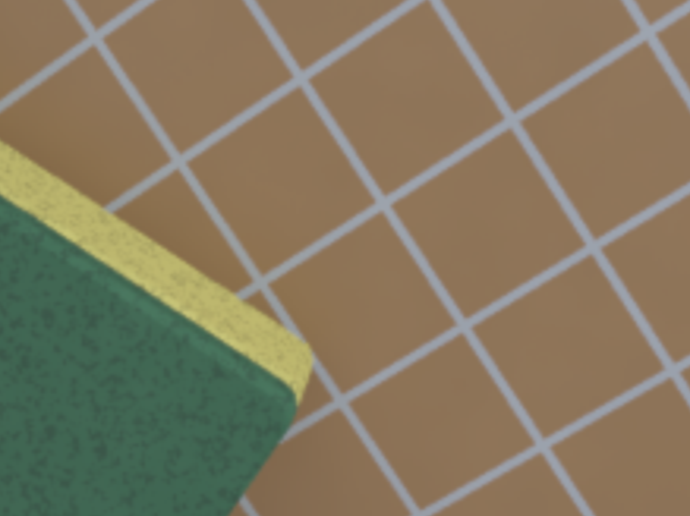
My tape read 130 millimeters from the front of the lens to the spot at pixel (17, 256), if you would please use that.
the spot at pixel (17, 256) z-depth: 130 millimeters
